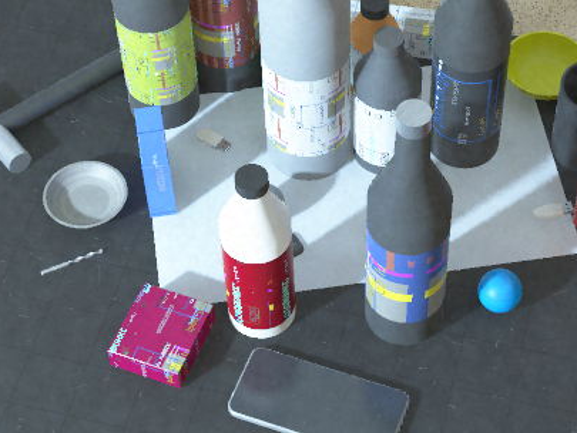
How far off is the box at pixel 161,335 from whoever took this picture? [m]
1.48

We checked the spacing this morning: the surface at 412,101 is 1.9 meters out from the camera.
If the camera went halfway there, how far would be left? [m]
0.95

